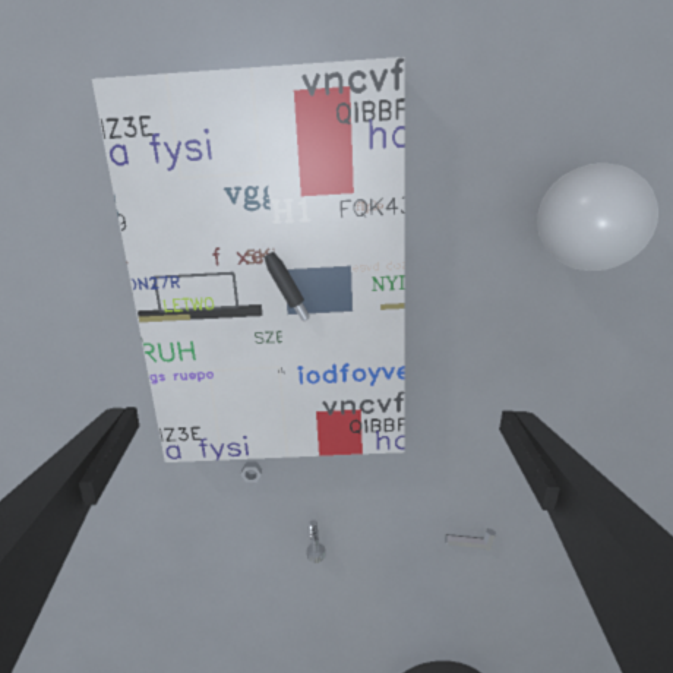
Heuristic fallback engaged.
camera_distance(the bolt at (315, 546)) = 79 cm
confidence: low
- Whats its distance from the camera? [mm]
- roughly 382 mm
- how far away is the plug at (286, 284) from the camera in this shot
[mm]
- roughly 281 mm
